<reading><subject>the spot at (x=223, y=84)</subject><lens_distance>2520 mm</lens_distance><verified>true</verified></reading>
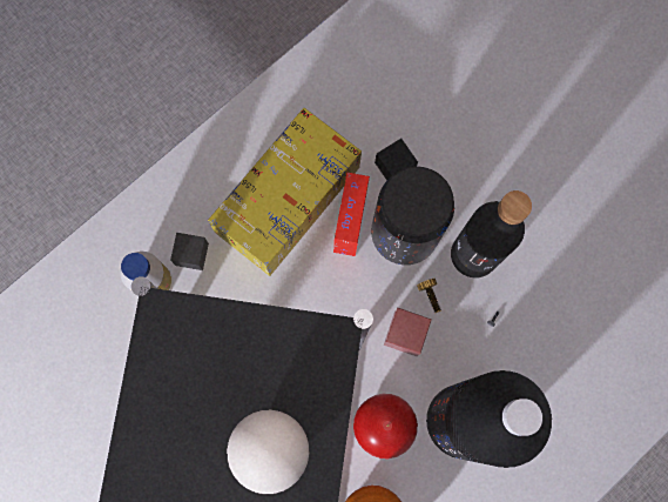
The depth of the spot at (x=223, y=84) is 2520 mm.
